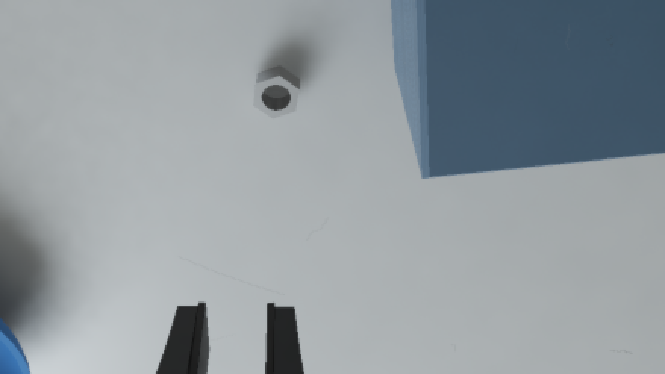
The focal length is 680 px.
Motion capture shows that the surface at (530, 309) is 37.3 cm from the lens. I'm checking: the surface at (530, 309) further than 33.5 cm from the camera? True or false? true
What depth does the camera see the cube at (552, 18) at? 18.3 cm
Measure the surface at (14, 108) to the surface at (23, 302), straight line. 12.4 cm
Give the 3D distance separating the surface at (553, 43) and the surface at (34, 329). 31.3 cm
